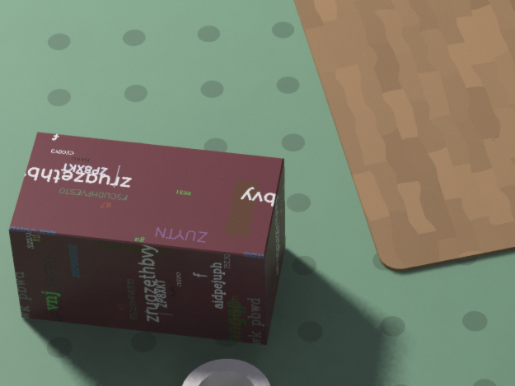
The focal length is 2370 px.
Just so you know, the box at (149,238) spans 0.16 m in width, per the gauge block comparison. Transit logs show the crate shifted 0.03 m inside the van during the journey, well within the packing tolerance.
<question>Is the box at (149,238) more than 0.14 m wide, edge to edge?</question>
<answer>yes</answer>
